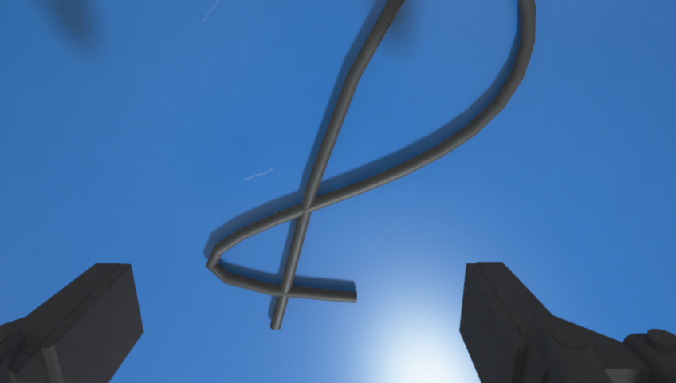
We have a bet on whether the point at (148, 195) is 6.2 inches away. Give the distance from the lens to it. About 5.7 inches.
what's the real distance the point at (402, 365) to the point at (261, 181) About 3.8 inches.
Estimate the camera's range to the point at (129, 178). About 5.6 inches.
